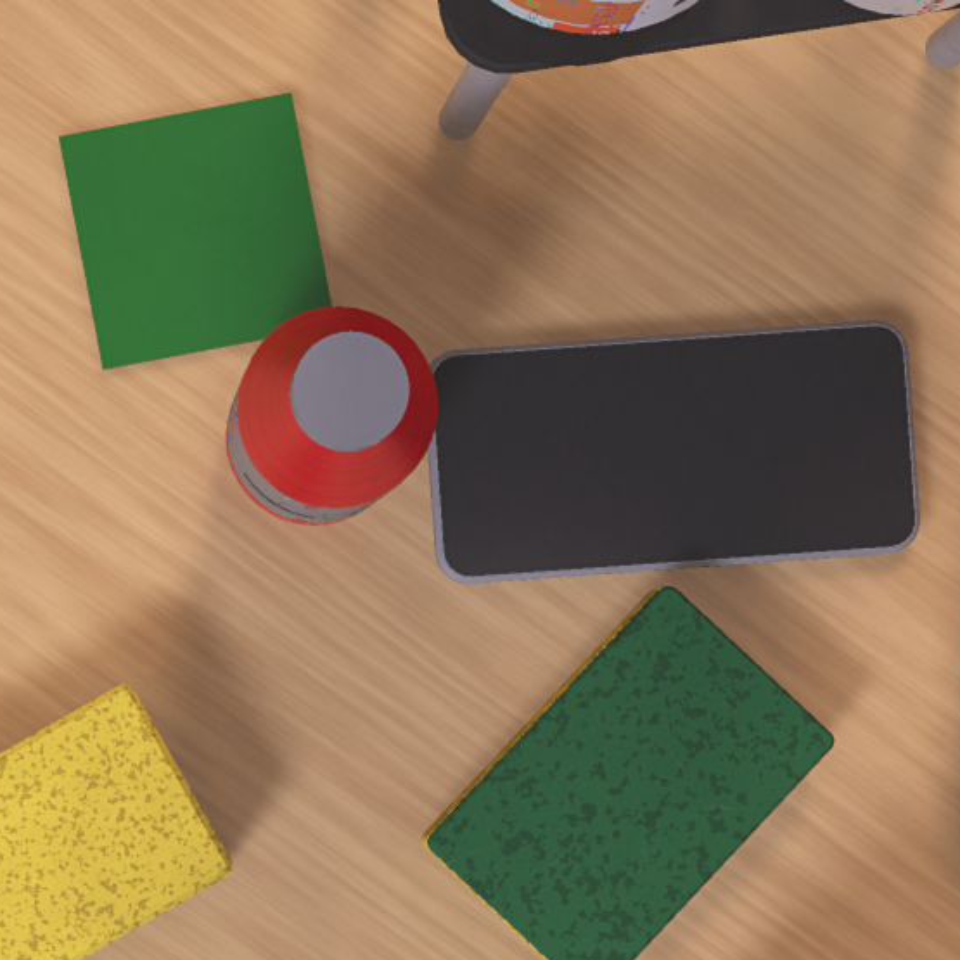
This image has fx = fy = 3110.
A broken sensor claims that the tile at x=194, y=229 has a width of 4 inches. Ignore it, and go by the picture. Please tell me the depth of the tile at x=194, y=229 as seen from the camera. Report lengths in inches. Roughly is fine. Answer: Looks like 37 inches.
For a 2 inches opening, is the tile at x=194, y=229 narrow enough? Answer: Nope.
